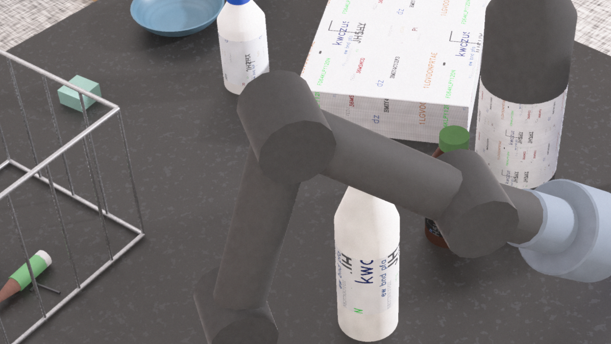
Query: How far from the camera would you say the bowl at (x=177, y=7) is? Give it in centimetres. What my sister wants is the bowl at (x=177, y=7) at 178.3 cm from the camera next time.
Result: 154.4
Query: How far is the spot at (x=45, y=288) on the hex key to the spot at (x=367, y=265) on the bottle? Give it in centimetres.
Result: 35.9
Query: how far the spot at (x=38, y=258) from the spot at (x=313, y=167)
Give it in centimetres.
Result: 47.5
